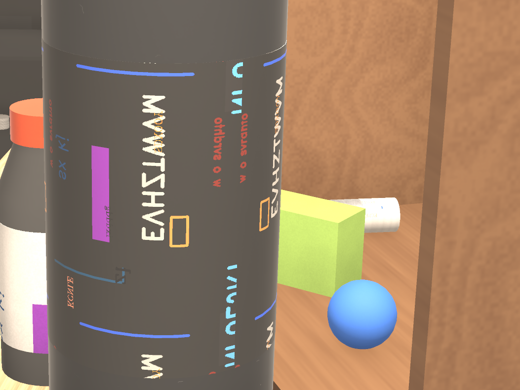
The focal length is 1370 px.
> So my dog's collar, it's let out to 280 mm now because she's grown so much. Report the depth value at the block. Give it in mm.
641 mm
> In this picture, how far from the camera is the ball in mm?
574 mm
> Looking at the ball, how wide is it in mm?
29 mm
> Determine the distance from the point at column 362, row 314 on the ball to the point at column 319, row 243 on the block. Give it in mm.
74 mm
